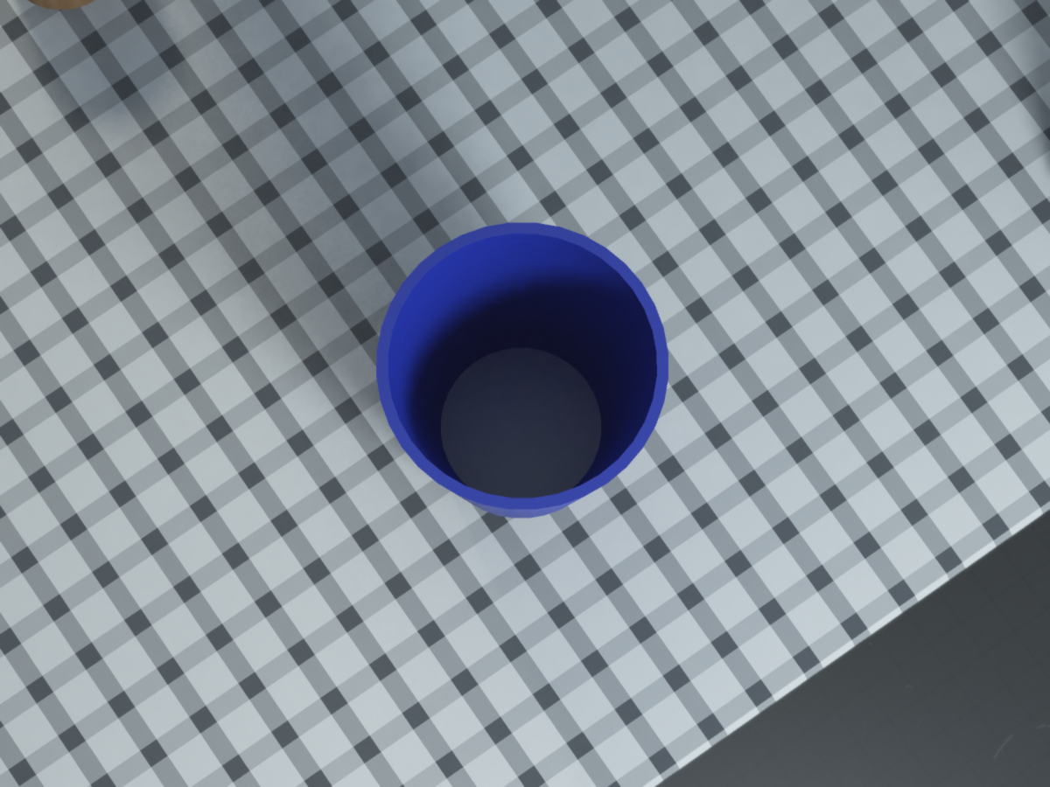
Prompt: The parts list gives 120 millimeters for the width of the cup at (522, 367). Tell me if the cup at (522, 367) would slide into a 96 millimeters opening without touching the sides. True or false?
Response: false

